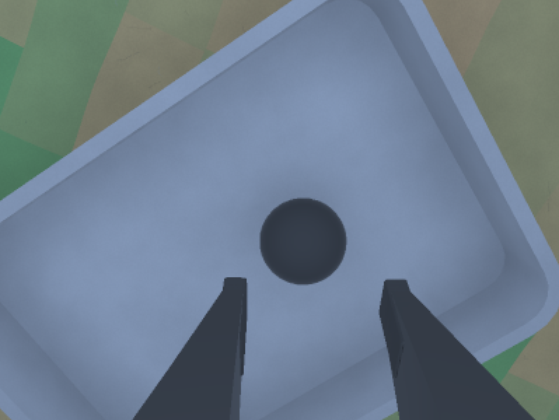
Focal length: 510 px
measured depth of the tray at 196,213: 246 millimeters
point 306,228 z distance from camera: 213 millimeters
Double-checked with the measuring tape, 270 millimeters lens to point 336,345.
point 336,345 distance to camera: 270 millimeters
